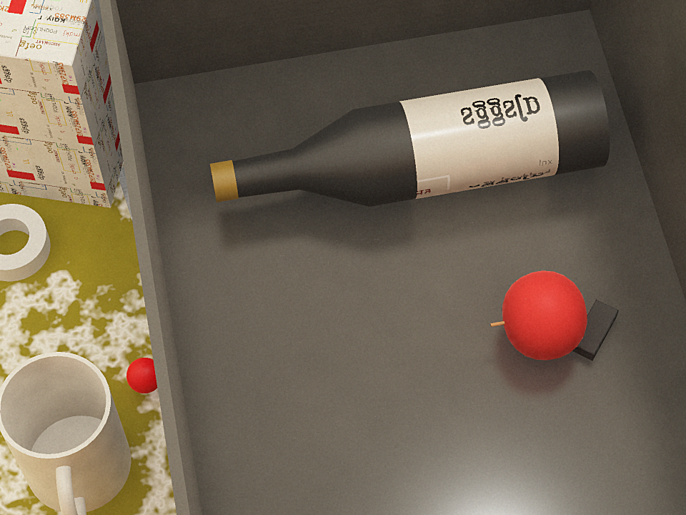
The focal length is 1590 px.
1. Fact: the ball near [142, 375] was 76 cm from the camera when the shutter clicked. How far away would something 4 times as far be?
That comes to 304 cm.
